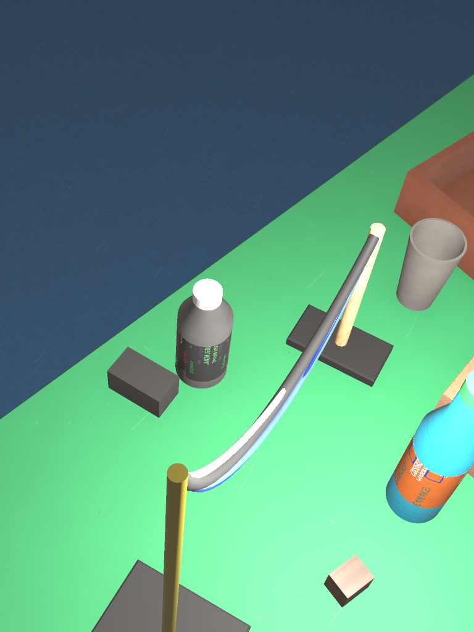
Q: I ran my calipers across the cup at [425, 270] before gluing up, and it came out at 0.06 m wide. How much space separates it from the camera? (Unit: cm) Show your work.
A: Physical size ≈ 6.0 cm (as stated)
Opposite edges: (406, 251), (448, 278)
Size in pixels = √((448 − 406)² + (278 − 251)²) = 50 px
Focal length ≈ 850 px
Distance = focal length × physical size ÷ size in pixels = 850 × 6.0 ÷ 50 = 102.0 cm
